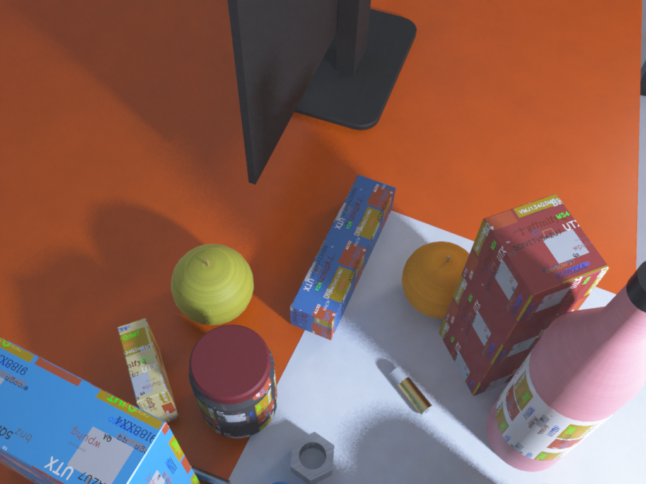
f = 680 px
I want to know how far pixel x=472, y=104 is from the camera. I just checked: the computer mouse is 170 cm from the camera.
~89.1 cm
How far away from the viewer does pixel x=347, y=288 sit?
~69.4 cm
